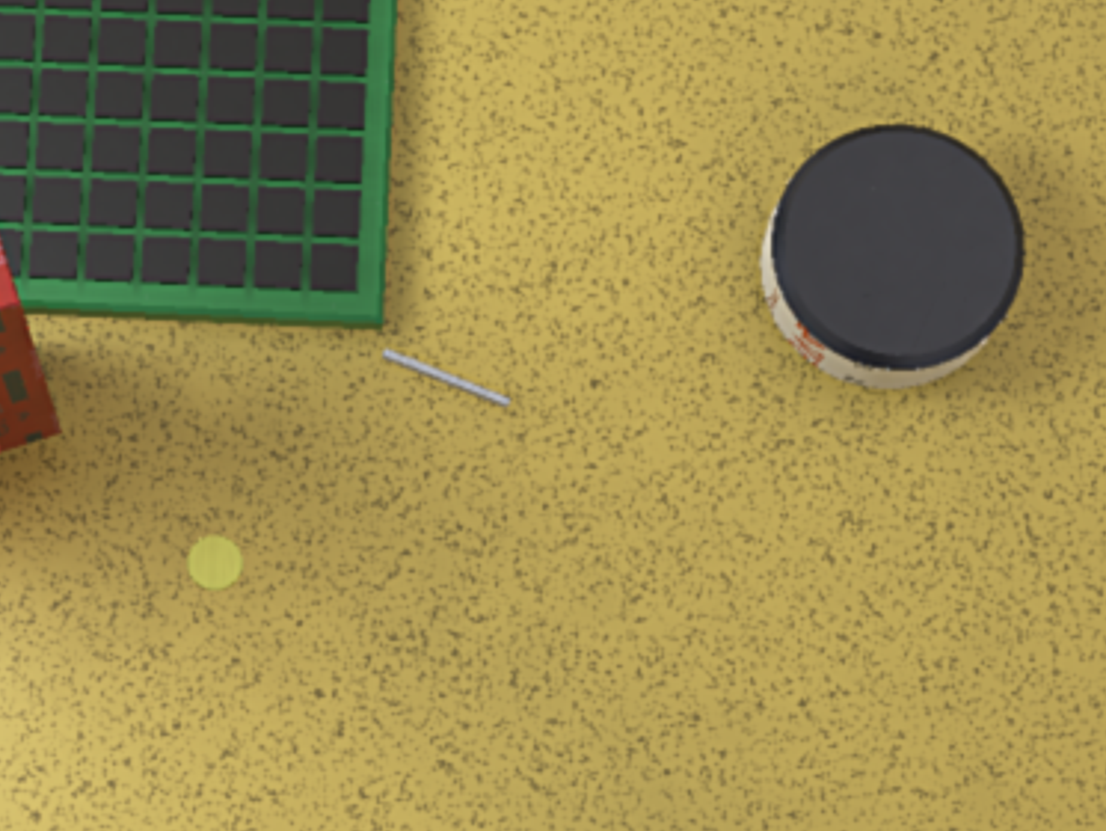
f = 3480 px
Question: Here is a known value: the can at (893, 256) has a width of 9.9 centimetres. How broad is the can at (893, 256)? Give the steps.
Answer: Real size ≈ 9.9 cm (as stated)
So the width is 9.9 cm.
